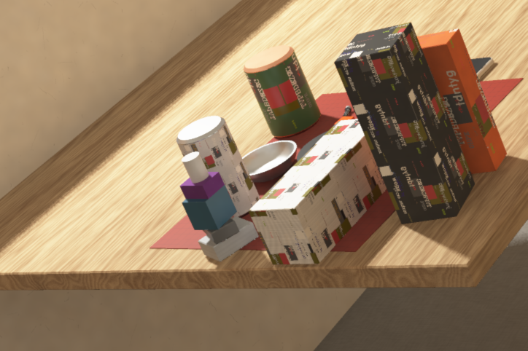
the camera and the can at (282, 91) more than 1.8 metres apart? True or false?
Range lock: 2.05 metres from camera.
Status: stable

True

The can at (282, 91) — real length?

0.12 metres

